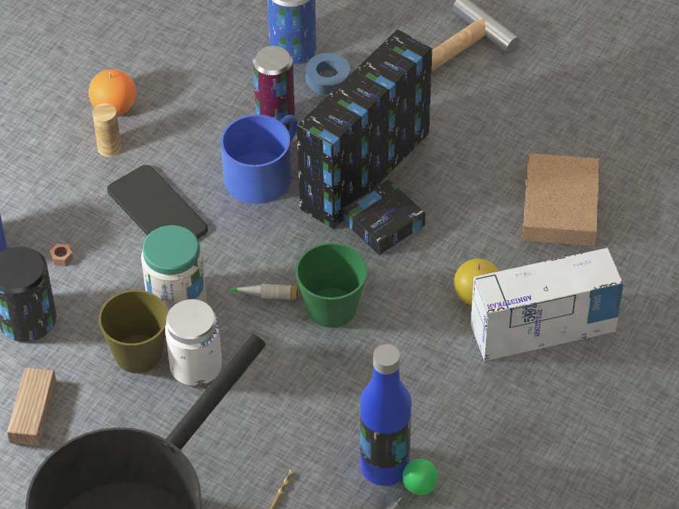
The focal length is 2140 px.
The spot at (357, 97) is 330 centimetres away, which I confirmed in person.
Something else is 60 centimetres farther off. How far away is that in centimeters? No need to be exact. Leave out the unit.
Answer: 390
